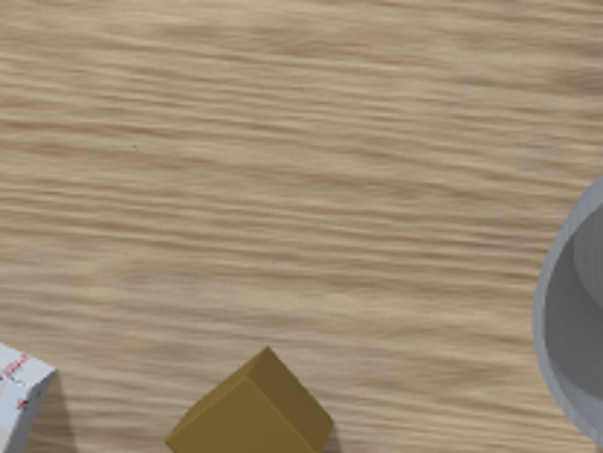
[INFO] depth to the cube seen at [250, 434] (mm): 408
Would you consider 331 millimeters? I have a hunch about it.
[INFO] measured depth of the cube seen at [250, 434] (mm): 408
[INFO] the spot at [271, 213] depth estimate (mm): 431
